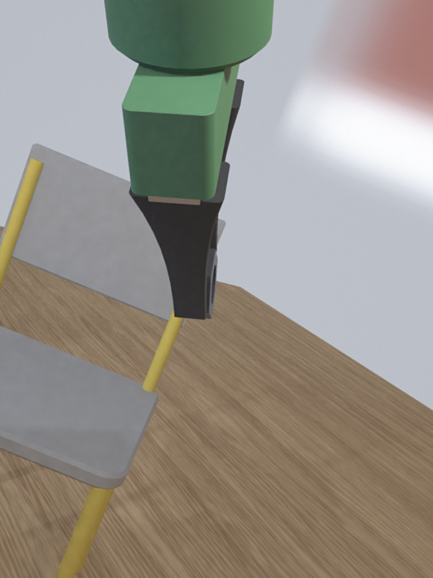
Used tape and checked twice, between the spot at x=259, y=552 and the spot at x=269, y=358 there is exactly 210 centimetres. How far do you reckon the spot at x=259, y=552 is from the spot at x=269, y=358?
210 centimetres

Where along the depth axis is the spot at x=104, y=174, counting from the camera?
approx. 128.6 centimetres

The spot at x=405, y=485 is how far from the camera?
approx. 274.1 centimetres

